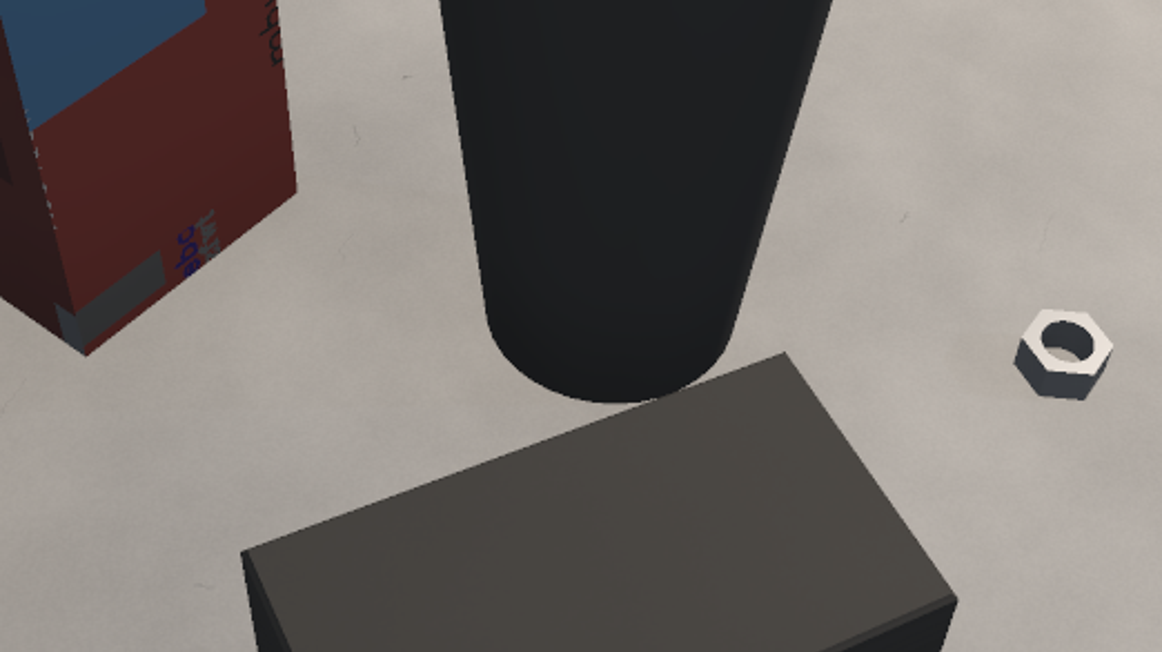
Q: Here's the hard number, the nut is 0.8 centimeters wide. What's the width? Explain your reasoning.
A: Actual size = 0.8 cm (given)
No estimate is needed, so the answer is 0.8 cm.
